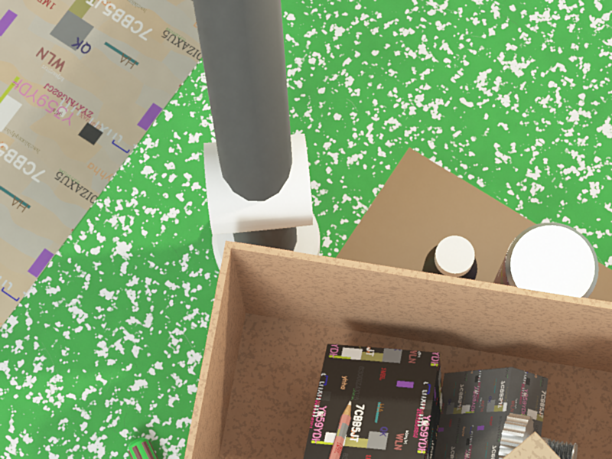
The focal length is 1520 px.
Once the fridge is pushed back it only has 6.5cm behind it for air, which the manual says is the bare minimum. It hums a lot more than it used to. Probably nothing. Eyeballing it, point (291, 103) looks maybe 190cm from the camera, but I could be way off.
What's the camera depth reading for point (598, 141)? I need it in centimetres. 134.5
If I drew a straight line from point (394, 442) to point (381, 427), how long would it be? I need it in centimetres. 1.7
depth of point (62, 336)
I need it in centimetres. 130.3
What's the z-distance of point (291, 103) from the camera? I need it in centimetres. 135.8
